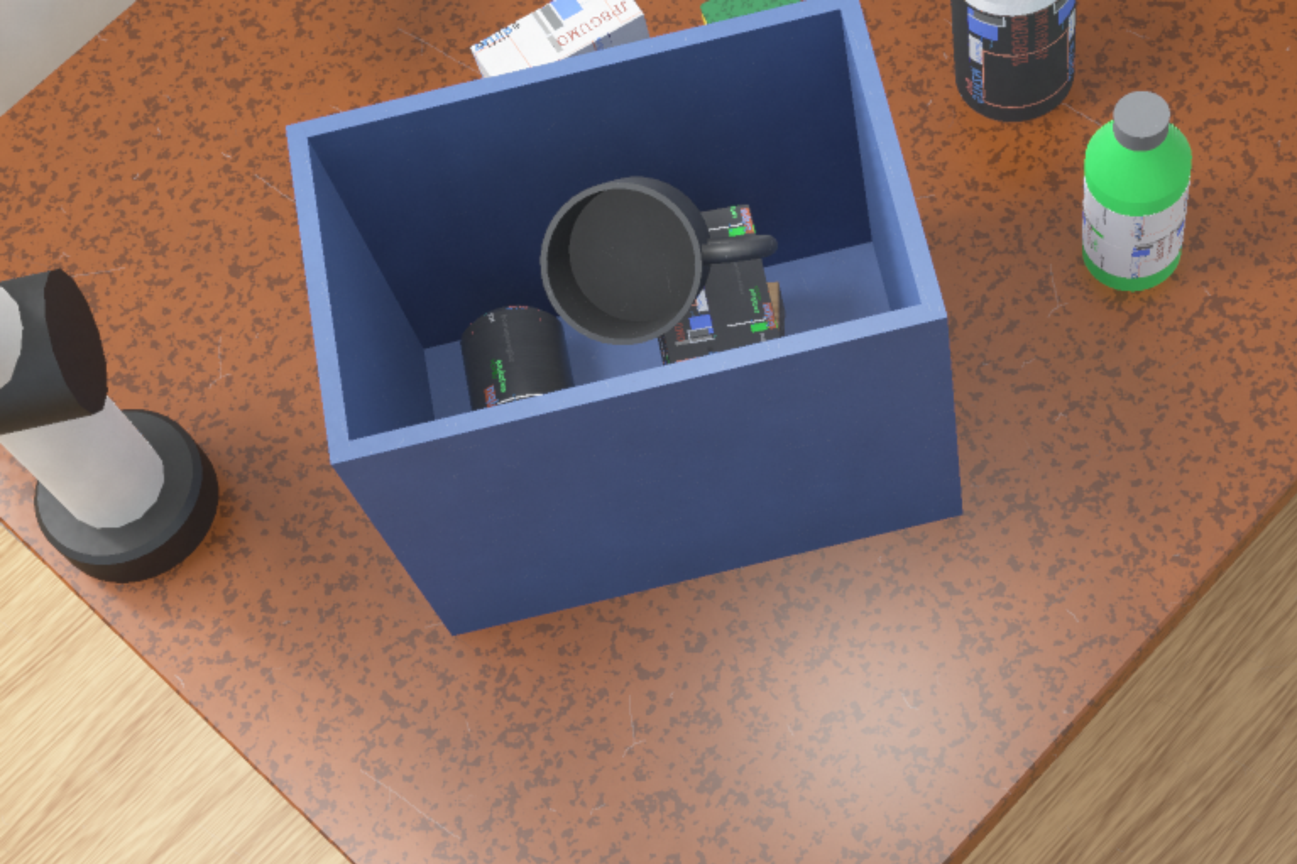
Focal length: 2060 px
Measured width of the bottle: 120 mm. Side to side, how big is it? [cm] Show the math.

Actual size: about 12.0 cm (your figure)
No estimate is needed, so the answer is 12.0 cm.
